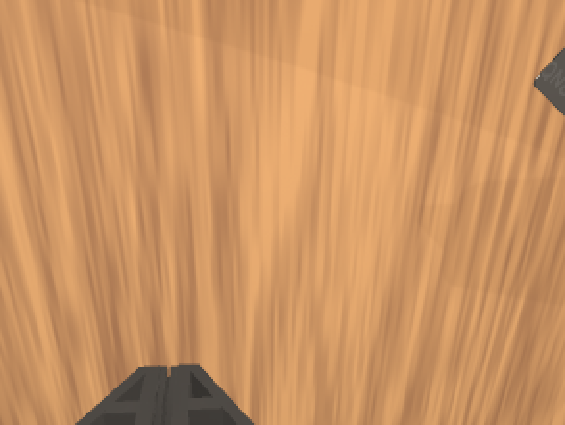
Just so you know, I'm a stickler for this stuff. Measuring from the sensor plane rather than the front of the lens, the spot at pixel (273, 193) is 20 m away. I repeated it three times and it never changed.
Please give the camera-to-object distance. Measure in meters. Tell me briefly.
I think there's been a mix-up: it looks like 0.237 m, not 20 m.
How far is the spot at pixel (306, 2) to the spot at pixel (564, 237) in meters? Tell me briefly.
Around 0.182 m.
